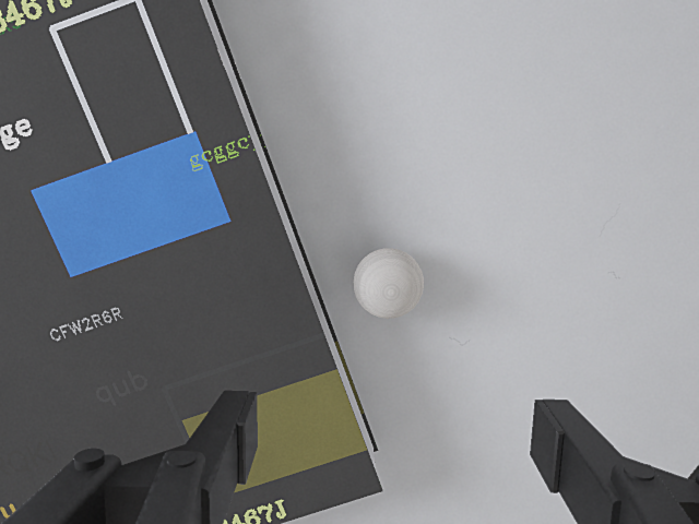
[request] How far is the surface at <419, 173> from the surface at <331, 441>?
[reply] 4.1 inches
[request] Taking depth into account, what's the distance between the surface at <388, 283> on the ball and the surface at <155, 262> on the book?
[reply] 3.1 inches
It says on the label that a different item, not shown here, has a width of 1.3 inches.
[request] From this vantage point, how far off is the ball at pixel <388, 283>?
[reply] 8.4 inches
